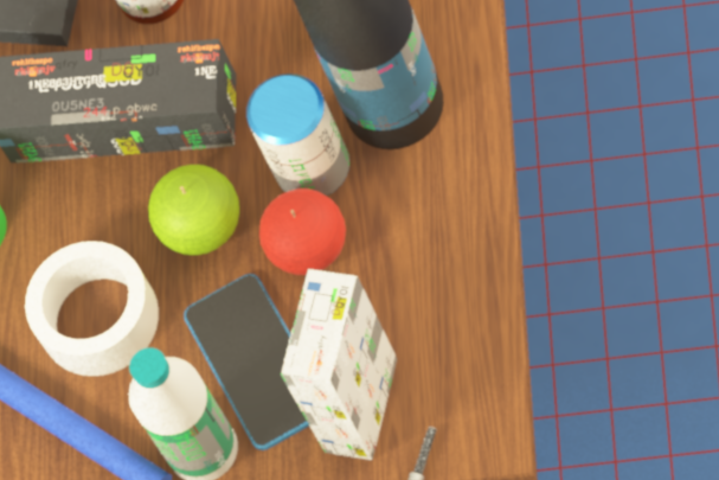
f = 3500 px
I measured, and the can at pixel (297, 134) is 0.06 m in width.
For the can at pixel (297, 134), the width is 0.06 m.
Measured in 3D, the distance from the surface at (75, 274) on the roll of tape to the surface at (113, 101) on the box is 0.14 m.
